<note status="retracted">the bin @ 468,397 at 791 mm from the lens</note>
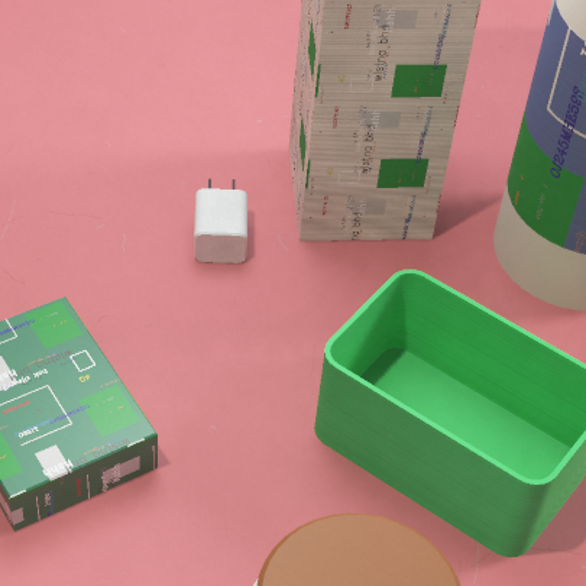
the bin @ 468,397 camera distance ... 698 mm
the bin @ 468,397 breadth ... 126 mm
